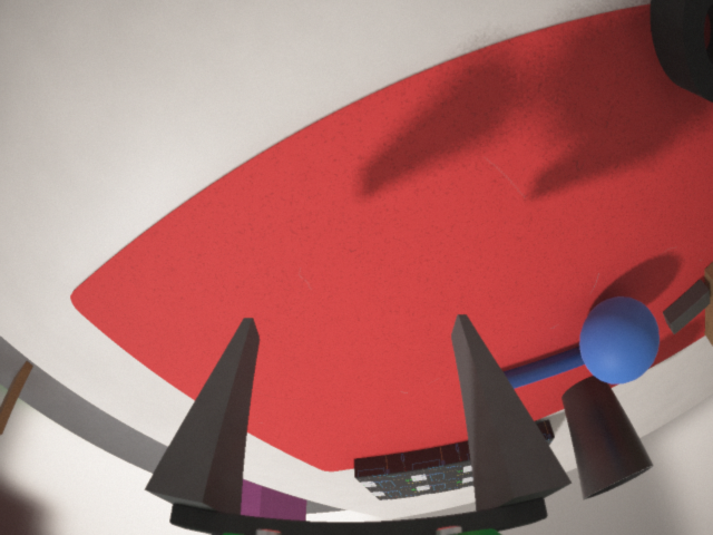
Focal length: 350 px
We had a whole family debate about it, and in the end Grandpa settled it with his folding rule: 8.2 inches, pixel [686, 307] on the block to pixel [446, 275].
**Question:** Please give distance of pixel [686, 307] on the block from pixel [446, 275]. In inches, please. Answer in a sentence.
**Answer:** The distance from pixel [686, 307] on the block to pixel [446, 275] is 8.2 inches.

